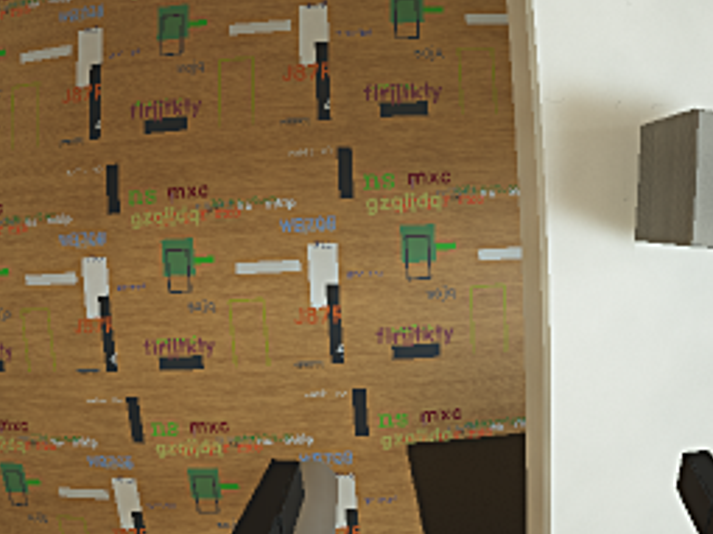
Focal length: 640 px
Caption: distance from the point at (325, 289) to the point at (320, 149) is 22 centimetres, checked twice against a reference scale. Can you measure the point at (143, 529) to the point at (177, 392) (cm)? 27.8 centimetres
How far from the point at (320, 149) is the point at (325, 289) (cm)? 22 centimetres
